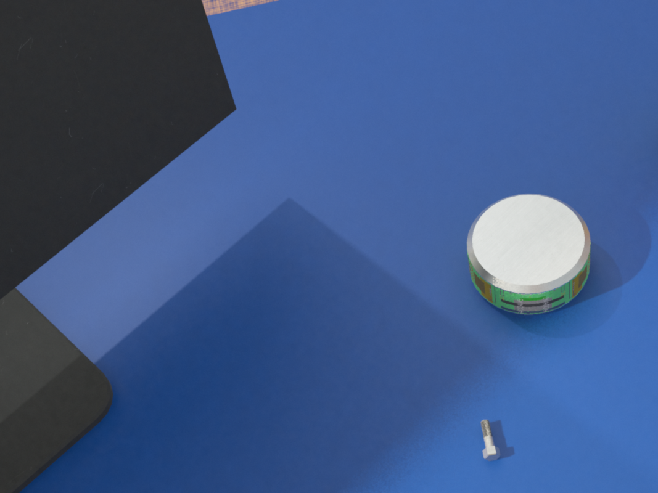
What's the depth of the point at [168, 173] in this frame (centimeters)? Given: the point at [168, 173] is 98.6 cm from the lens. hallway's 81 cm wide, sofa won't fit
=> 98.6
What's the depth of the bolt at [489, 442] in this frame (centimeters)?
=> 80.1
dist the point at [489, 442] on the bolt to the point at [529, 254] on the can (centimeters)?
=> 13.5
